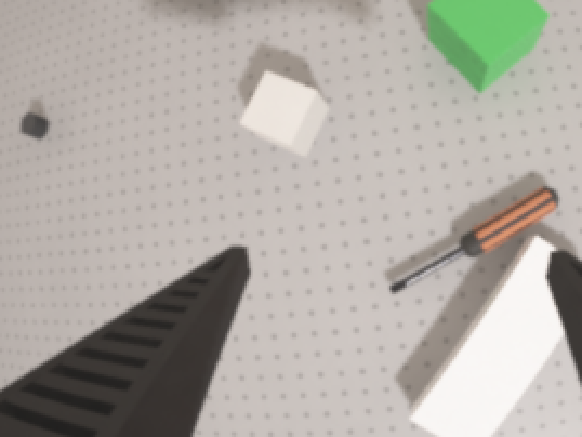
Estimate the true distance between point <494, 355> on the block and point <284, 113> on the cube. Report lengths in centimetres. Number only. 17.3
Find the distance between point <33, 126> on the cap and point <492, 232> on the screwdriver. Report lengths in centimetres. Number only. 33.3
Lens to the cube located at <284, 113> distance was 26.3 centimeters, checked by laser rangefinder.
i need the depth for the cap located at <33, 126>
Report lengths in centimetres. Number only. 34.1
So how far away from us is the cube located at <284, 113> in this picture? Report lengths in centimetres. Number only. 26.3
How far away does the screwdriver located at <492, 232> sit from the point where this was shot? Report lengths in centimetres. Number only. 24.5
